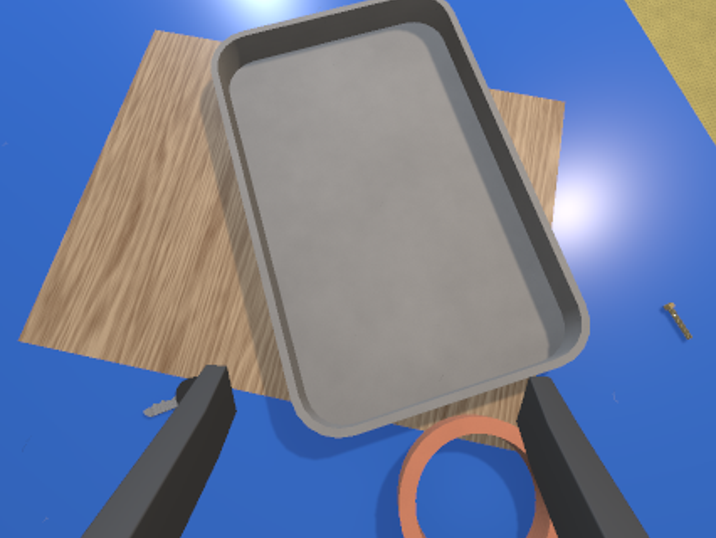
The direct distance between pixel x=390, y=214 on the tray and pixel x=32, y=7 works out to 363 millimeters.
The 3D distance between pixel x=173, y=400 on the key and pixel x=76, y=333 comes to 86 millimeters.
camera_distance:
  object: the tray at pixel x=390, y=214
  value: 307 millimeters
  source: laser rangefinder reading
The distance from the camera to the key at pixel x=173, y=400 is 280 millimeters.
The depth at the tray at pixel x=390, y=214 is 307 millimeters.
